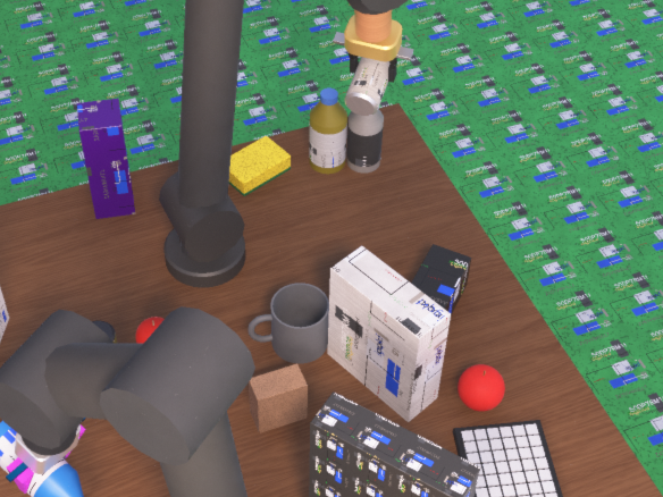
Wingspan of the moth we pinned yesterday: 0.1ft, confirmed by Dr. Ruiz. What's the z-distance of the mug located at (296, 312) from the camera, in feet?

5.9ft

